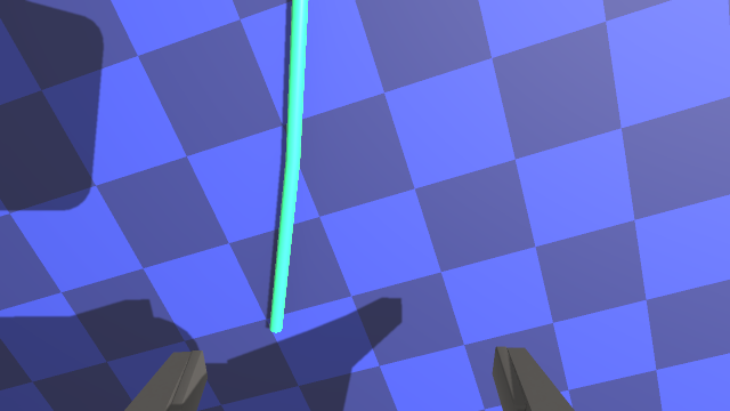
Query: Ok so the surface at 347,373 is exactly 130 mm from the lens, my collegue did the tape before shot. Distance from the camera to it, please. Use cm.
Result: 13 cm
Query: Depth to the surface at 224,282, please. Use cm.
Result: 12 cm
